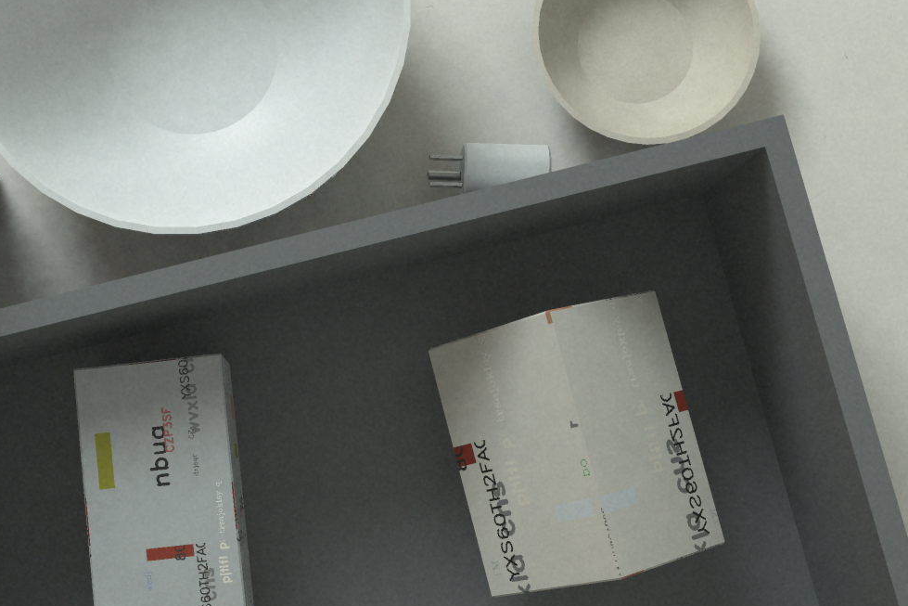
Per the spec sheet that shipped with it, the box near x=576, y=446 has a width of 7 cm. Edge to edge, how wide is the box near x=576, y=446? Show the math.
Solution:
Physical size ≈ 7.0 cm (as stated)
Answer: 7.0 cm
